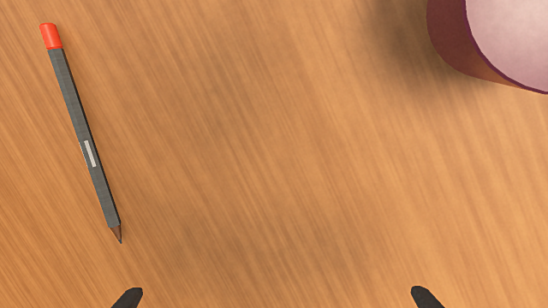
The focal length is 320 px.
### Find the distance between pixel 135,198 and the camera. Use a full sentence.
Relative to the camera, pixel 135,198 sits at a depth of 186 mm.

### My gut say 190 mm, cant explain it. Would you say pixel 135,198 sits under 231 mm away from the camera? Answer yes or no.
Yes

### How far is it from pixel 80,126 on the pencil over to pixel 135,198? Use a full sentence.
In the real scene, pixel 80,126 on the pencil and pixel 135,198 are separated by 49 mm, point to point.

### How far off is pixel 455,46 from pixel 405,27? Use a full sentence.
The straight-line distance between pixel 405,27 and pixel 455,46 is 36 mm.

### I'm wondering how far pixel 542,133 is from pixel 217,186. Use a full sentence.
The 3D distance between pixel 217,186 and pixel 542,133 comes to 143 mm.

